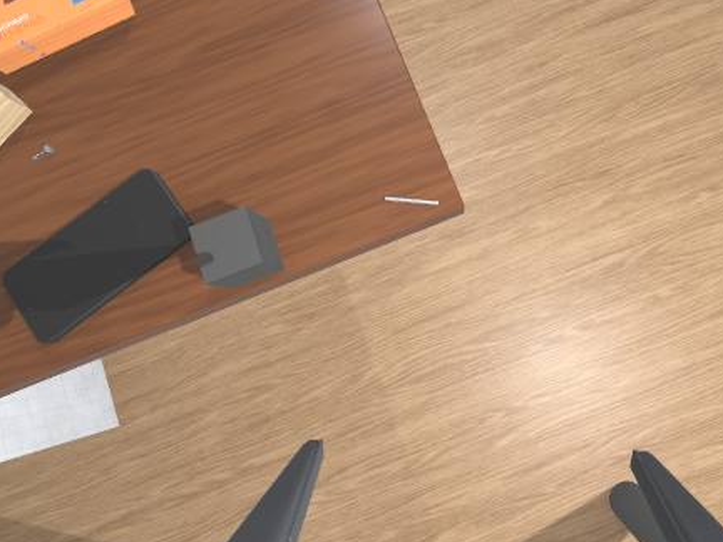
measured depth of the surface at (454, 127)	123.4cm
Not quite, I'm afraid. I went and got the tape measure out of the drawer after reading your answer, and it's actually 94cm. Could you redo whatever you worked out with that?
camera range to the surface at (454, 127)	94cm
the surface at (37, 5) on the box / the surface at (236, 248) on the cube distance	22.5cm
